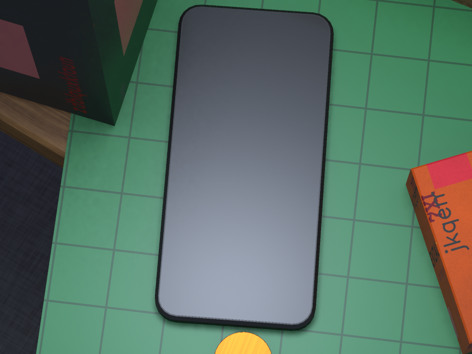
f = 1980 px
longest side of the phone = 5.7 in
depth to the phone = 34.2 in
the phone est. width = 2.7 in
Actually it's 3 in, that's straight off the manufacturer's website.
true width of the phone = 3 in
